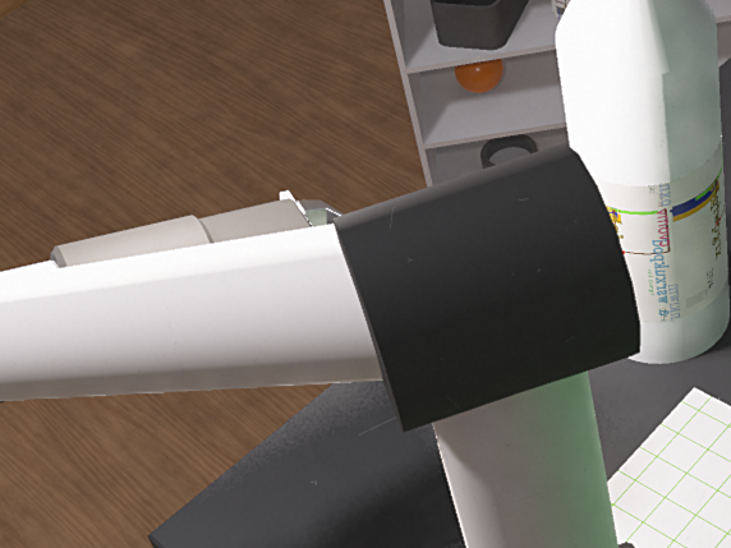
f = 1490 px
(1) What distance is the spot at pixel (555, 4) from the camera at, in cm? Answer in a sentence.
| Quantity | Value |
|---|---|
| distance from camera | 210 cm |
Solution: The distance from the camera to the spot at pixel (555, 4) is 210 cm.
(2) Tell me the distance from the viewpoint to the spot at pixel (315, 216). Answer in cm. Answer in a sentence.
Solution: The spot at pixel (315, 216) sits 78.2 cm from the camera.
